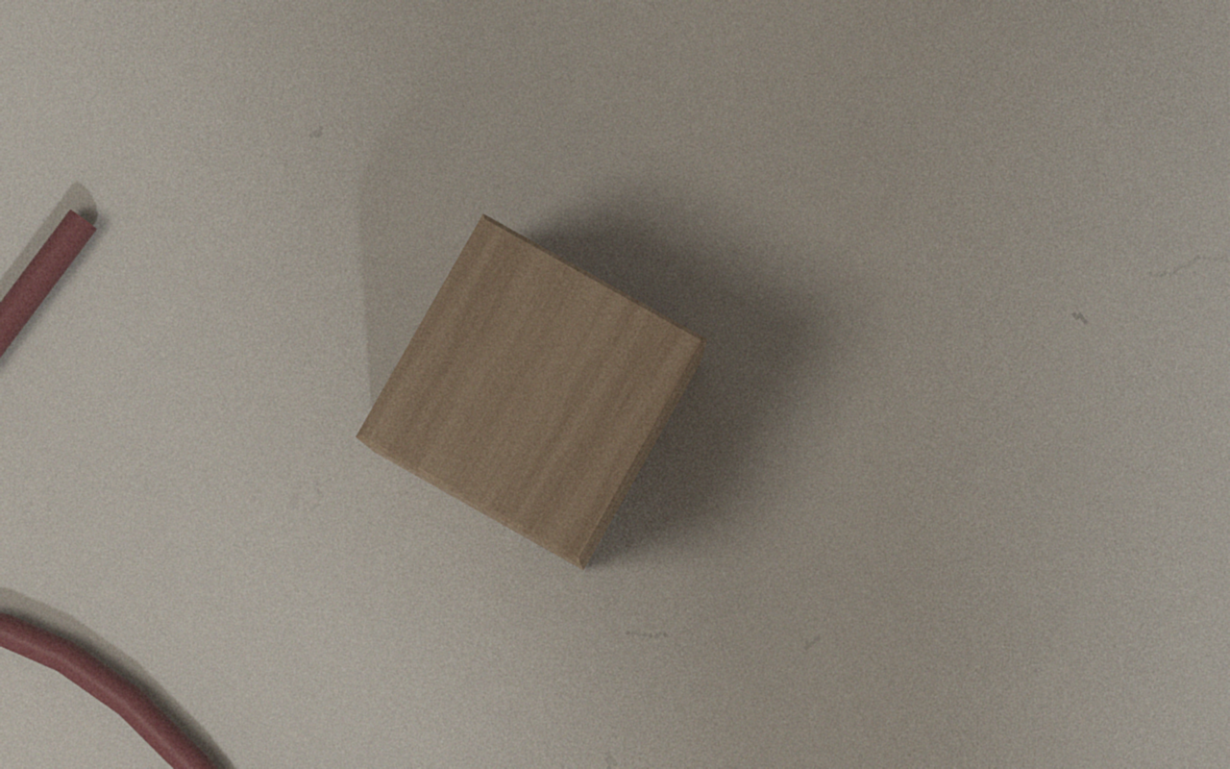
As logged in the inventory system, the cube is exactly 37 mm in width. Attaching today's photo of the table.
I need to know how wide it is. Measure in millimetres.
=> 37
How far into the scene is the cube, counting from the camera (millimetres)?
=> 454
